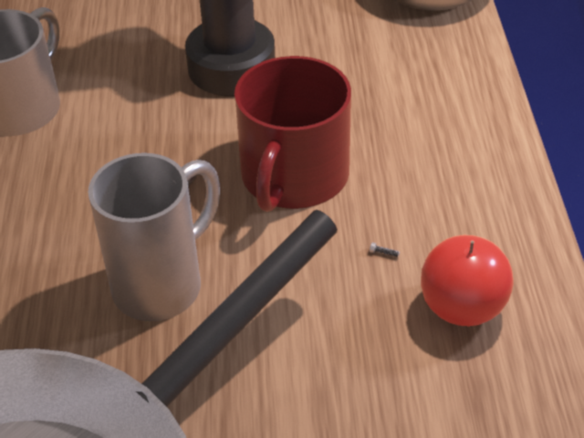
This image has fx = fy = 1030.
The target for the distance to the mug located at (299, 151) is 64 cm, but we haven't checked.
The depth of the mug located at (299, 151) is 75.9 cm.
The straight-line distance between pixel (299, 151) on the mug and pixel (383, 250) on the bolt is 9.7 cm.
